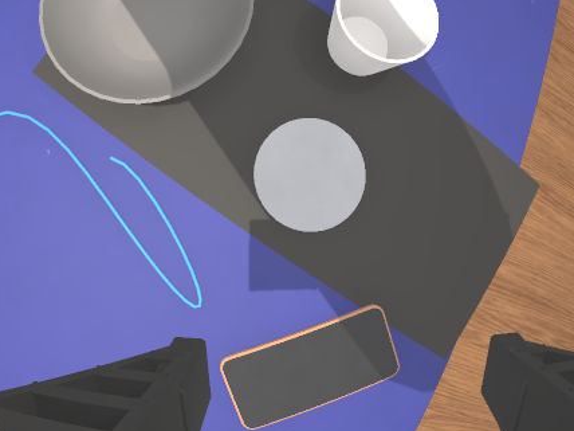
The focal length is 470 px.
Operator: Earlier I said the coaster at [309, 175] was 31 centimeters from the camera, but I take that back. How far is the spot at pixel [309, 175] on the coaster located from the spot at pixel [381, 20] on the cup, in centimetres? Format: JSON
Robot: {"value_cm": 15.8}
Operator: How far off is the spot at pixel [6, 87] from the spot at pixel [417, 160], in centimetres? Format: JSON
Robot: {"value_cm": 37.9}
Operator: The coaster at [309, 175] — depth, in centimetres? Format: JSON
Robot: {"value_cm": 39.3}
